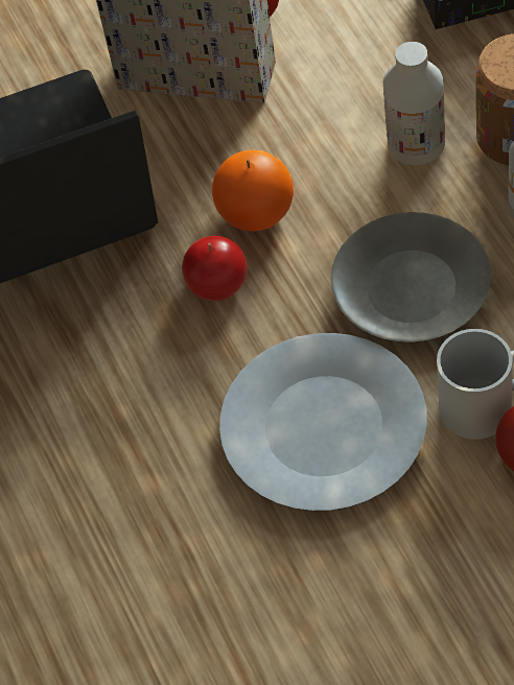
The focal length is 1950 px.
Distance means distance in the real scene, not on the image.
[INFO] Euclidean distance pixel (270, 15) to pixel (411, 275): 0.4m
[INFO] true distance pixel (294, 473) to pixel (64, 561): 0.2m
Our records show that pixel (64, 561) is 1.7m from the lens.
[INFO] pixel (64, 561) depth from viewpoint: 1.7m
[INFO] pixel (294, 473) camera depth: 1.7m
